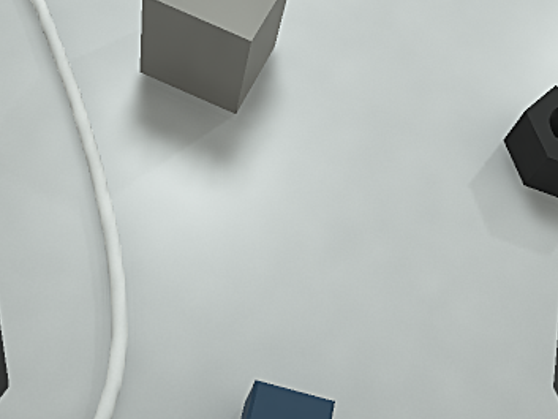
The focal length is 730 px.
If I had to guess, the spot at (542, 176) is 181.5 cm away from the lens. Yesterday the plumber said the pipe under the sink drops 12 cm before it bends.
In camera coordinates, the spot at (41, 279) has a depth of 23.3 cm.
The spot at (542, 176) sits 27.9 cm from the camera.
